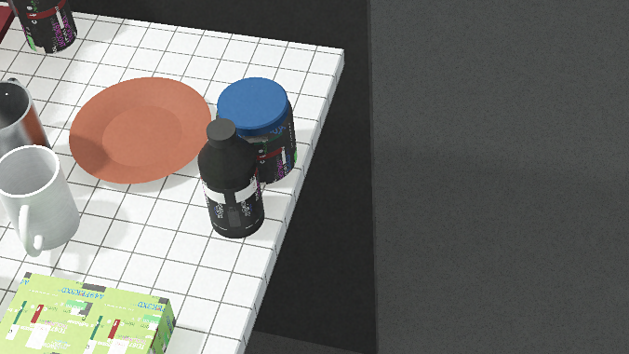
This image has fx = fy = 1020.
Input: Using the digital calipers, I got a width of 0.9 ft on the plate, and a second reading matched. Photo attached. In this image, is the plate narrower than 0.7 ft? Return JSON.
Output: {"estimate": false}
